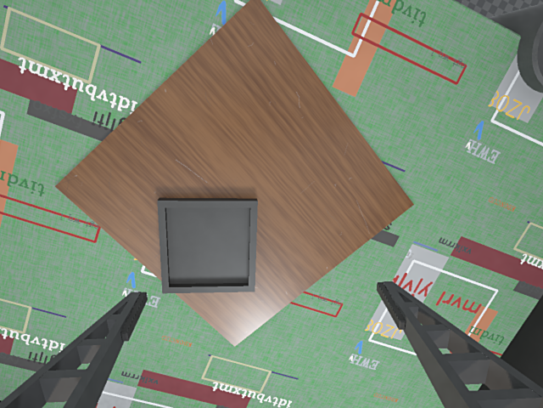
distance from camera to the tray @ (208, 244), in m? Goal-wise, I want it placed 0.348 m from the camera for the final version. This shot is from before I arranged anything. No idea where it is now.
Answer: 0.396 m
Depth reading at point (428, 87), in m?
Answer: 0.378 m
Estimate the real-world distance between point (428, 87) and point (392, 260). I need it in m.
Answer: 0.194 m
